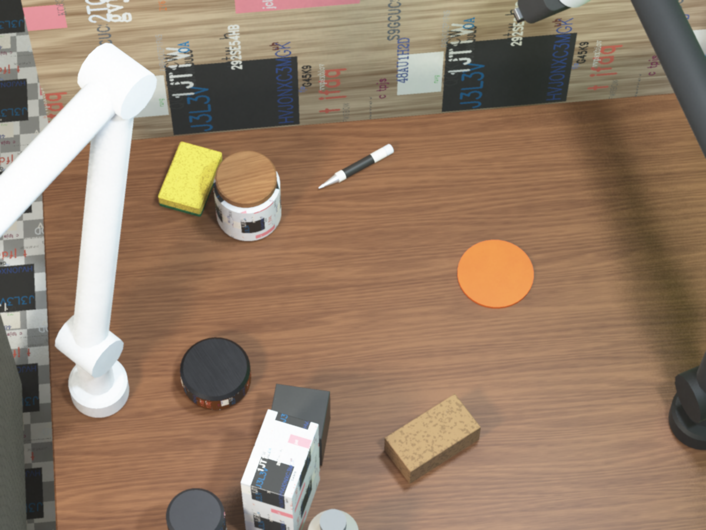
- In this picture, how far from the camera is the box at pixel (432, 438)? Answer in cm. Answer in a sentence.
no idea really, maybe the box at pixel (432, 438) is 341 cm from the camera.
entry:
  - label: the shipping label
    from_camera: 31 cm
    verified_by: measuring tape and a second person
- The z-distance from the camera to the box at pixel (432, 438) is 261 cm.
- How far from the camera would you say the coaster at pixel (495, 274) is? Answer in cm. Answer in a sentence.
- The scene depth at the coaster at pixel (495, 274) is 275 cm.
